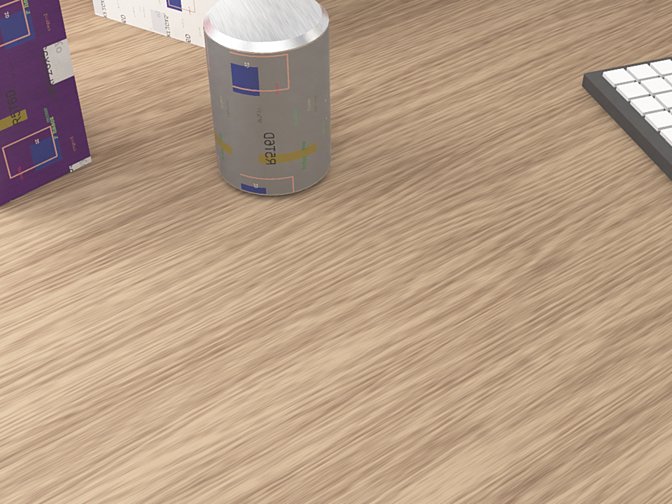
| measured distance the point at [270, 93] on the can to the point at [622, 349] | 244 mm |
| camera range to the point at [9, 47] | 604 mm |
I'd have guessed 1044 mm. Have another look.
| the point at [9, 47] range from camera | 604 mm |
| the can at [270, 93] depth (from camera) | 606 mm |
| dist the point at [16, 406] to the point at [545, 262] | 304 mm |
